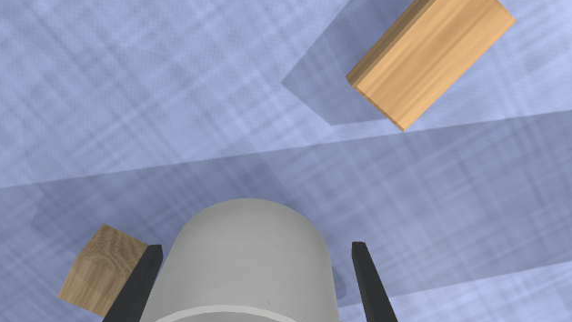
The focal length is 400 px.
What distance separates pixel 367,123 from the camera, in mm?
188
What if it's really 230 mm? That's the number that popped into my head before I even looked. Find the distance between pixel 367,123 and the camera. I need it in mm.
188
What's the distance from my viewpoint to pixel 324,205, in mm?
206
